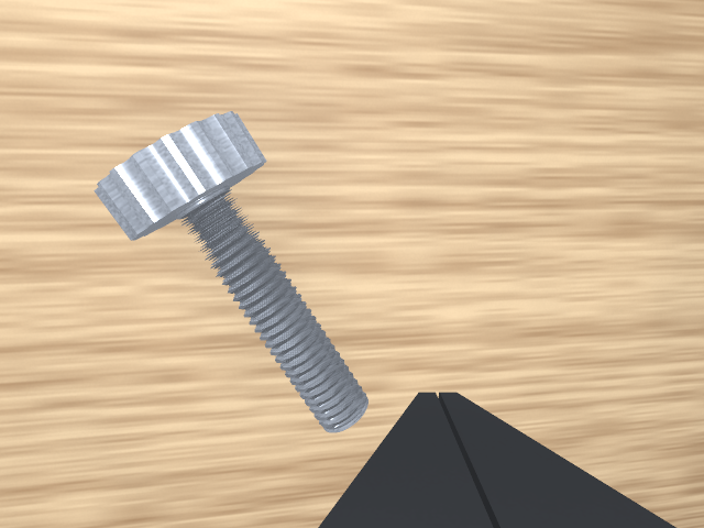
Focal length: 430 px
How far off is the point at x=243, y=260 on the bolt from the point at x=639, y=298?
0.177 m
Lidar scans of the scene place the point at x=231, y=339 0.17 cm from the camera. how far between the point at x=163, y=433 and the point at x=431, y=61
0.18 m
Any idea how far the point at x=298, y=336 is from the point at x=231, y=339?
0.042 m
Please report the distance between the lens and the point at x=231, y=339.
0.17 cm can't be right. It looks like about 0.169 m.
